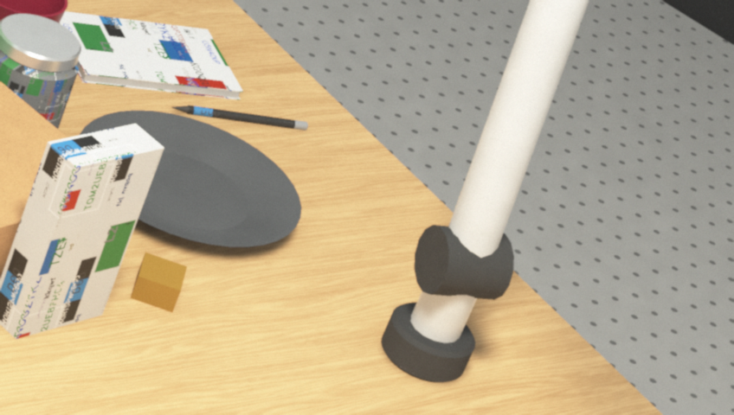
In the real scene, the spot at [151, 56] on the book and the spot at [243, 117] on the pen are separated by 0.12m, point to point.
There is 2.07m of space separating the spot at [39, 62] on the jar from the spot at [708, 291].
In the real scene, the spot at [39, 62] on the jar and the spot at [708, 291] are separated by 2.07m, point to point.
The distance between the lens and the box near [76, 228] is 2.02m.
